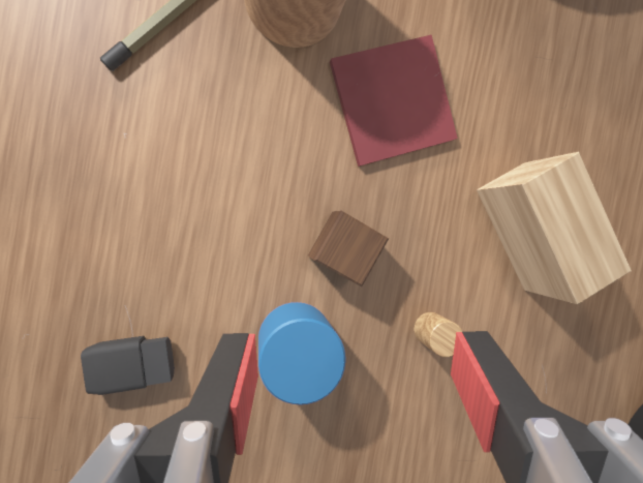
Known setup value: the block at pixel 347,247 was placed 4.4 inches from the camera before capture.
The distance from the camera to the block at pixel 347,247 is 4.4 inches.
